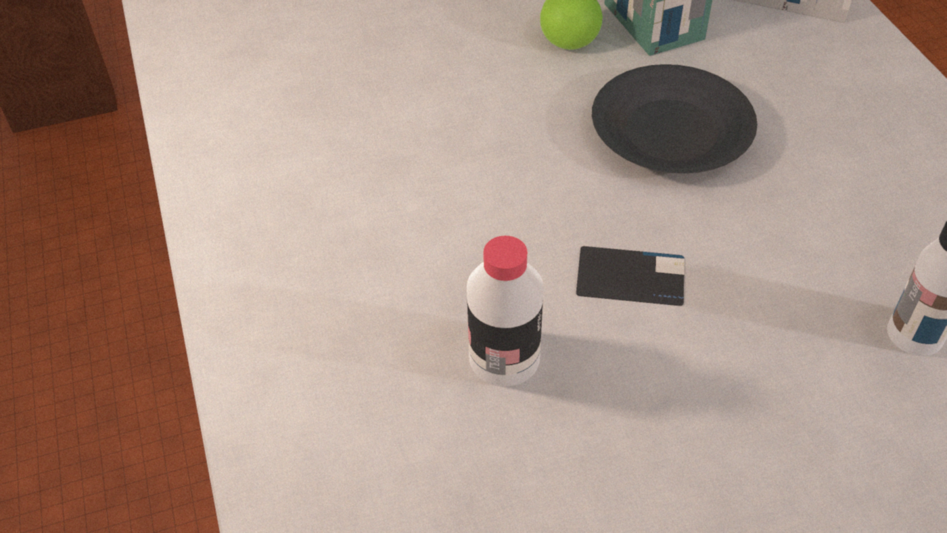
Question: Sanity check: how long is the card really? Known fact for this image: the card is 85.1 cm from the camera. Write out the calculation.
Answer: Distance from the camera ~ 85.1 cm (as stated)
Opposite edges: (578, 270), (683, 280)
Span in pixels = sqrt((683 - 578)**2 + (280 - 270)**2) = 105 px
Focal length ~ 1040 px
Real span = distance from the camera * span in pixels / focal length = 85.1 * 105 / 1040 = 8.6 cm
